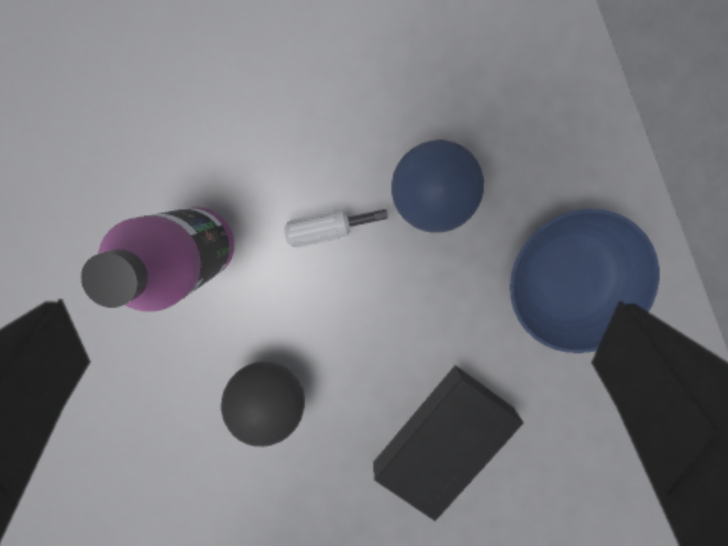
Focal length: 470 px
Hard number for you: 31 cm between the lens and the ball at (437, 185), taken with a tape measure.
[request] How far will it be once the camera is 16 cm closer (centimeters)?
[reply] 15 cm
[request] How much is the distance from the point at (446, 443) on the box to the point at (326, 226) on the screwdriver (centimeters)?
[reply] 20.5 cm
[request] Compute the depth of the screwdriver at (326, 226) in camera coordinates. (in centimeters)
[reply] 36 cm
